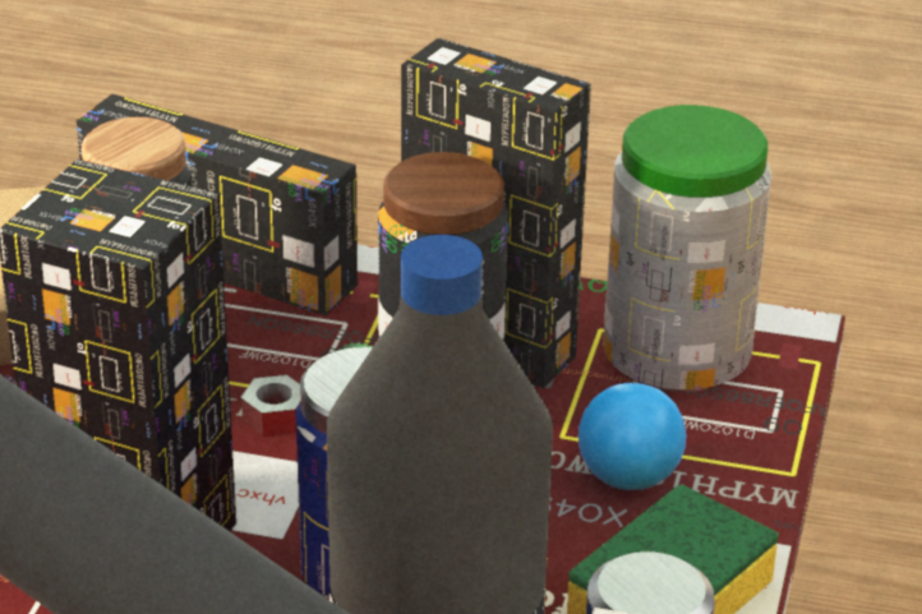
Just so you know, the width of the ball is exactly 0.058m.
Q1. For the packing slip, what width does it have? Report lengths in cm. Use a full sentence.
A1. The span of the ball from edge to edge is 5.8 centimetres.

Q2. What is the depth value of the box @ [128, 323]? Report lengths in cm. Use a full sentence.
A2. The box @ [128, 323] has a depth from the camera of 113.6 centimetres.

